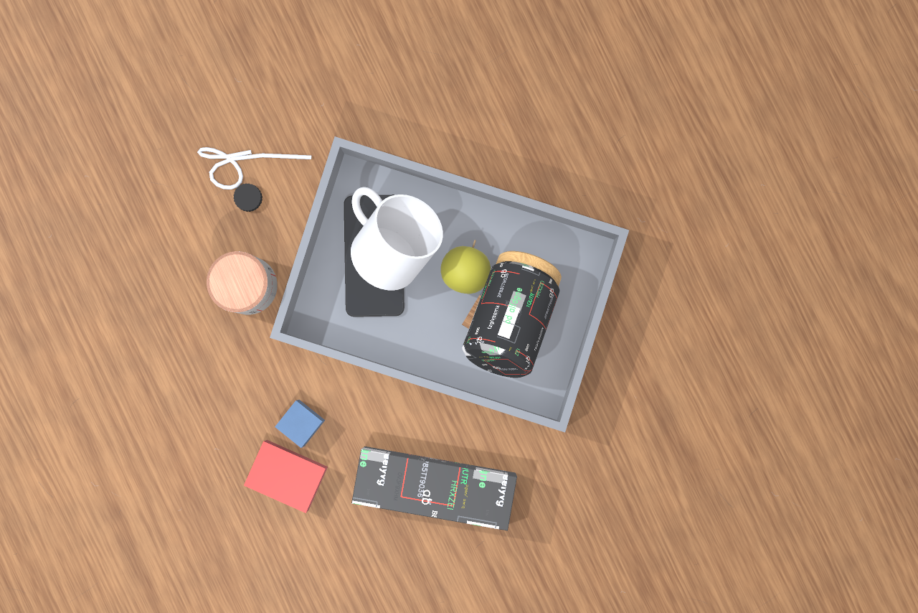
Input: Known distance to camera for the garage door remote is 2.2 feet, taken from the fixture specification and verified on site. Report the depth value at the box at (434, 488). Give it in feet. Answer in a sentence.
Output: I'd estimate 6.7 feet.
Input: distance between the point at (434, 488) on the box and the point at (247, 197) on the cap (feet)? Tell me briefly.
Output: About 1.4 feet.
